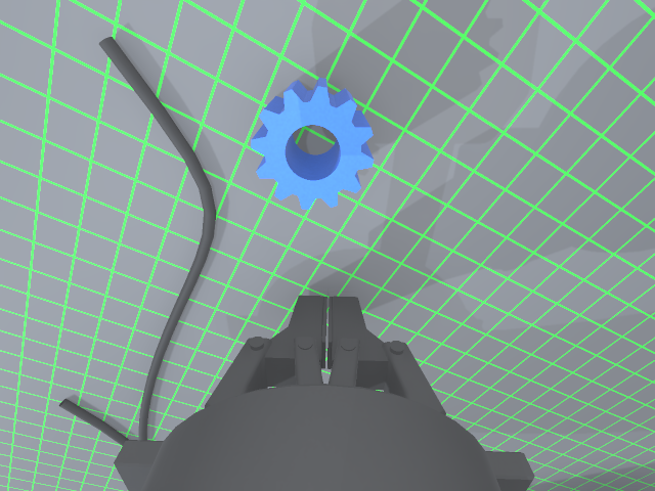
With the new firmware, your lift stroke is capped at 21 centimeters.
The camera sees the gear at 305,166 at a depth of 9.2 centimeters.
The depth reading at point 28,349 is 14.7 centimeters.
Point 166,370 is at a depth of 15.5 centimeters.
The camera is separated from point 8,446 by 18.6 centimeters.
